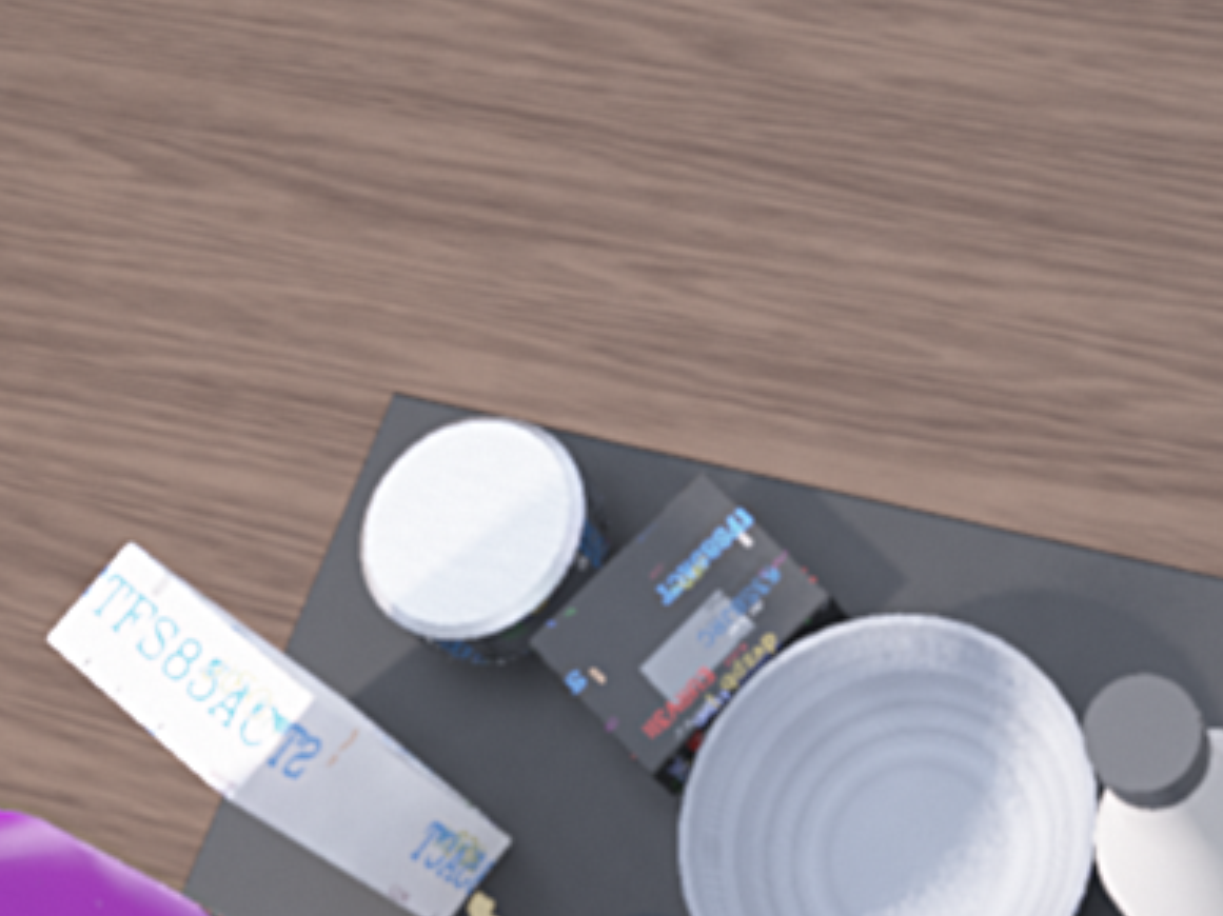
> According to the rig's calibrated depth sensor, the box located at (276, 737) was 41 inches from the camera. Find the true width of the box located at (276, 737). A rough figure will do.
The box located at (276, 737) measures 2 inches across.
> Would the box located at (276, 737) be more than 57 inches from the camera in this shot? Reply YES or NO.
NO.
